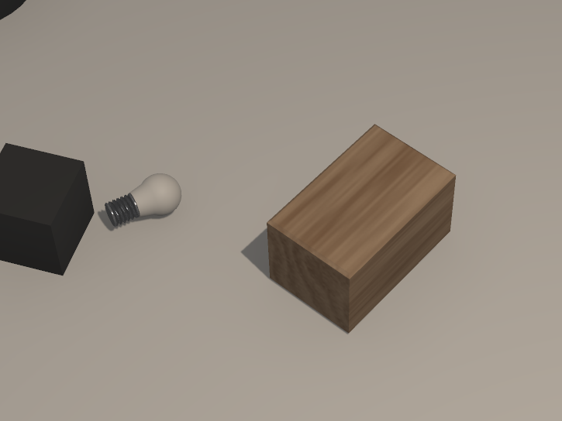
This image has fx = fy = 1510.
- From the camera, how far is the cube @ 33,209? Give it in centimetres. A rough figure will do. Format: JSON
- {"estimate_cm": 65}
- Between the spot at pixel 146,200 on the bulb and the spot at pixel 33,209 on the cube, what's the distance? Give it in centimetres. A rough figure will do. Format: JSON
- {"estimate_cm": 5}
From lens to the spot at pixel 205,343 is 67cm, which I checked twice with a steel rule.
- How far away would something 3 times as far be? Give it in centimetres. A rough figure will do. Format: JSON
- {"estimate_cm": 201}
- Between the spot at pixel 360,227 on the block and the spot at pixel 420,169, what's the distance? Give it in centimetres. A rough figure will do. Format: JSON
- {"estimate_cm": 4}
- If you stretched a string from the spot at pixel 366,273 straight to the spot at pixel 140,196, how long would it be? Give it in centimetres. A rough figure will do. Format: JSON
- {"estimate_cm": 12}
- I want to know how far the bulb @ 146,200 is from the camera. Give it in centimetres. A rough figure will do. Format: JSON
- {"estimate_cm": 70}
